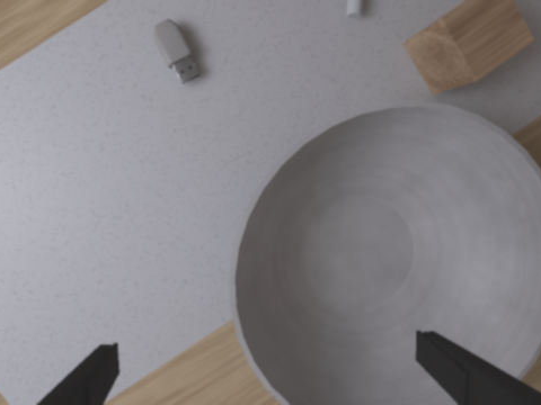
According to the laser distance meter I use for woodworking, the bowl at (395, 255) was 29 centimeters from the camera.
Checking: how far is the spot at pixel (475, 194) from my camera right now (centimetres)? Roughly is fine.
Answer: 26 centimeters
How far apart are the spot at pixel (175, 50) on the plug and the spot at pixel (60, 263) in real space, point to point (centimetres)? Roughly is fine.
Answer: 18 centimeters
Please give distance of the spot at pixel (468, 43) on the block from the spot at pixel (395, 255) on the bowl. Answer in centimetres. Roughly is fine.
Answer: 16 centimeters
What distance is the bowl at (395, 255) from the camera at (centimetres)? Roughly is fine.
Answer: 29 centimeters
